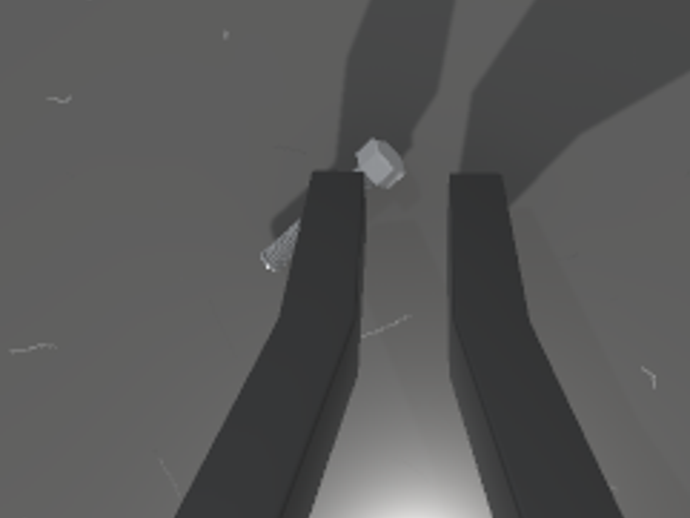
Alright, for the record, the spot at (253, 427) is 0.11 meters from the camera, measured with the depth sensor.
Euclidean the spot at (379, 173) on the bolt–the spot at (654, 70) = 0.041 meters
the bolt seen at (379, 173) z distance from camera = 0.14 meters
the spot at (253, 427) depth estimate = 0.11 meters
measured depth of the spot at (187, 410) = 0.17 meters
